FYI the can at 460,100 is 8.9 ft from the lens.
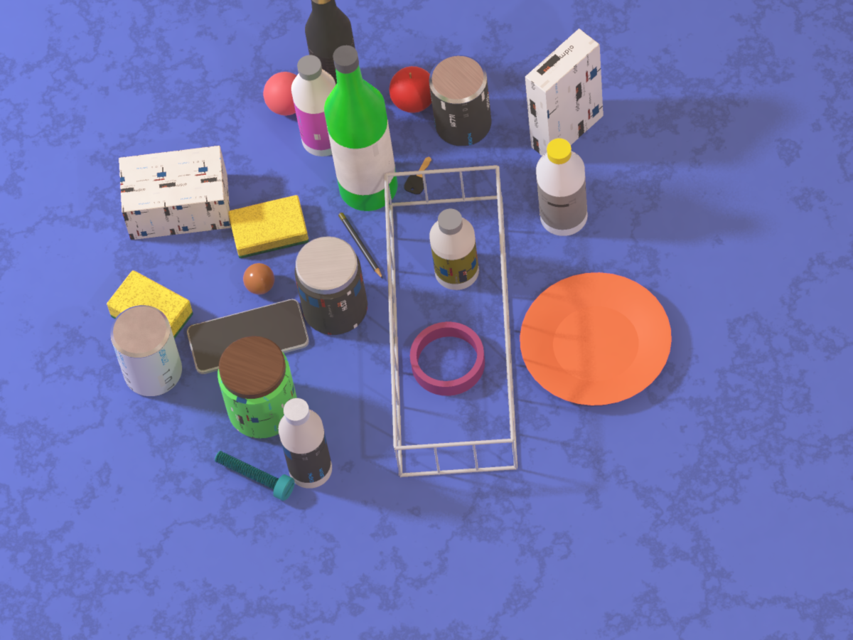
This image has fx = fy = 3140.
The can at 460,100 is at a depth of 8.9 ft.
